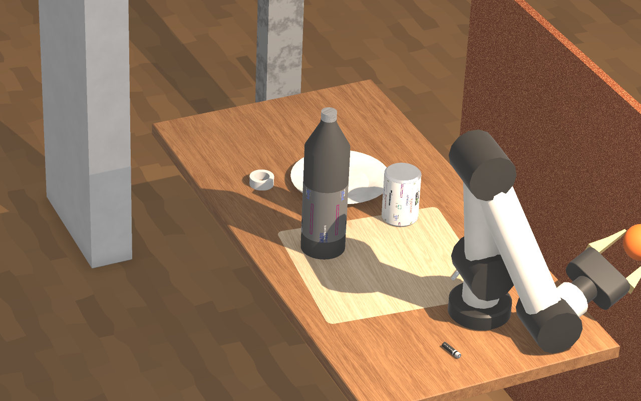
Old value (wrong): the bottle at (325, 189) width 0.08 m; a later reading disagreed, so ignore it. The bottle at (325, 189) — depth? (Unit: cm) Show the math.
Physical size ≈ 8.6 cm
Opposite edges: (303, 182), (348, 184)
Size in pixels = √((348 − 303)² + (184 − 182)²) = 45 px
Focal length ≈ 2090 px
Depth = focal length × physical size ÷ size in pixels = 2090 × 8.6 ÷ 45 = 399.4 cm
